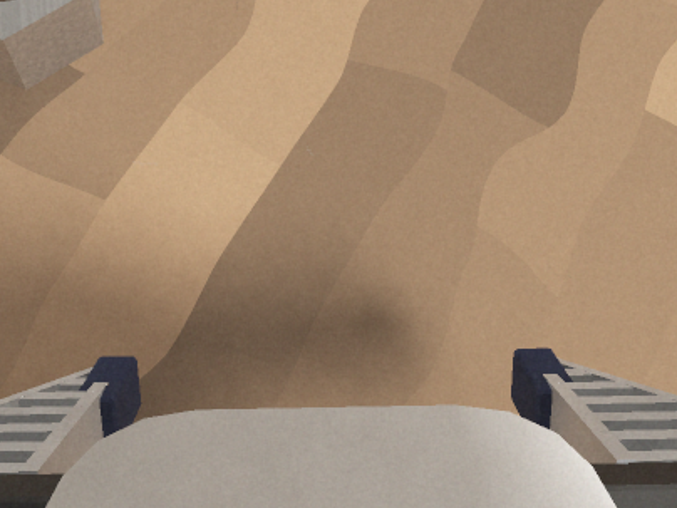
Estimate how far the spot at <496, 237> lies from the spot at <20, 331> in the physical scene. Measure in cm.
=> About 11.1 centimetres
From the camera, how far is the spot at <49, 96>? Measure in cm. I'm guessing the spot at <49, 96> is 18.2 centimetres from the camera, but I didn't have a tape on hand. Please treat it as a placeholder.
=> About 19.8 centimetres
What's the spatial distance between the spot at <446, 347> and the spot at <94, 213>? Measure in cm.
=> About 8.7 centimetres
